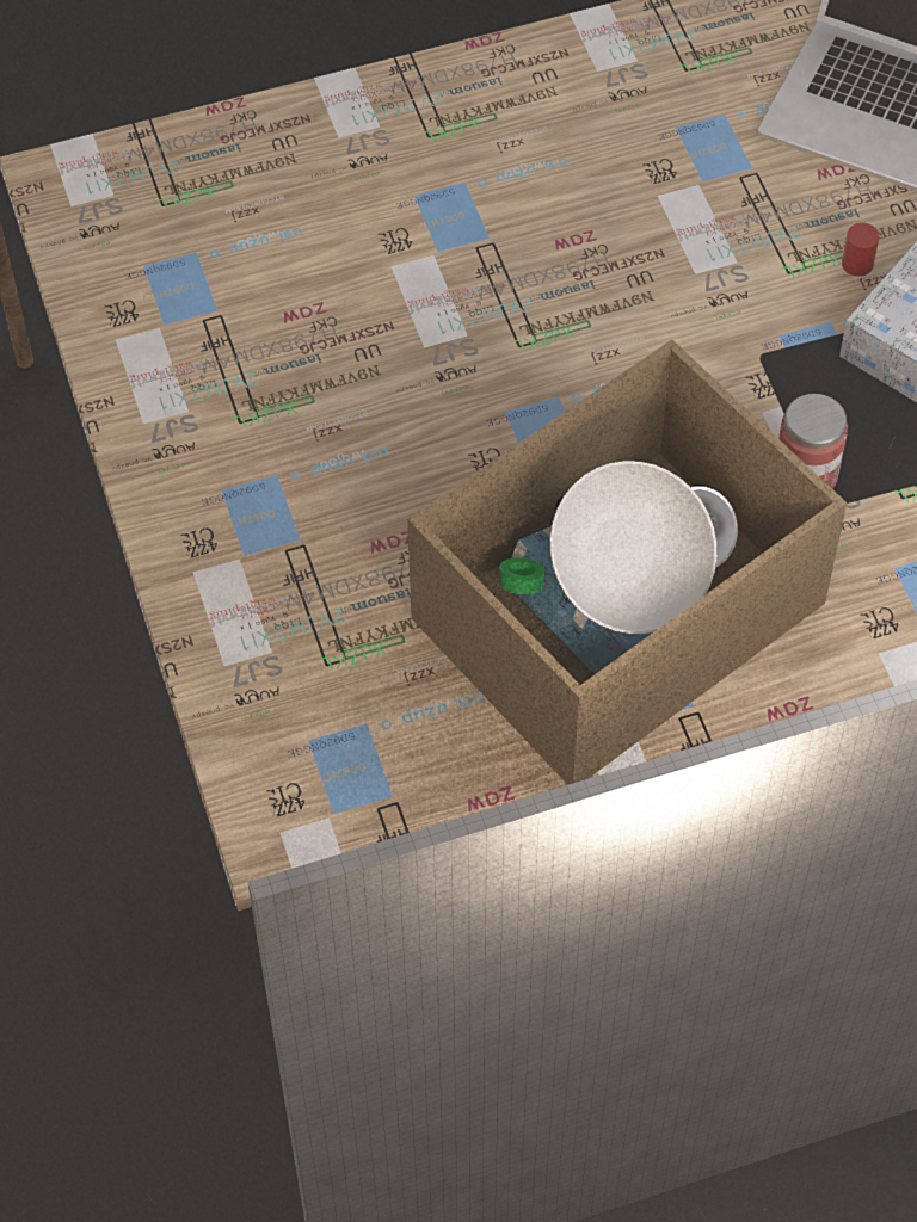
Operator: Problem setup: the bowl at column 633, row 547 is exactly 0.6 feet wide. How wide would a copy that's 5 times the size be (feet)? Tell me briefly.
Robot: Going by the figure you gave, it's 3 feet.
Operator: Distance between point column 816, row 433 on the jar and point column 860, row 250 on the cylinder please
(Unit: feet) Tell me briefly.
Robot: 1.1 feet
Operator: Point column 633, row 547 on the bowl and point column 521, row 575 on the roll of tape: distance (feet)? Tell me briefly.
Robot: 0.4 feet
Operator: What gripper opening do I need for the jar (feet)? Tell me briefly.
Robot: 0.3 feet
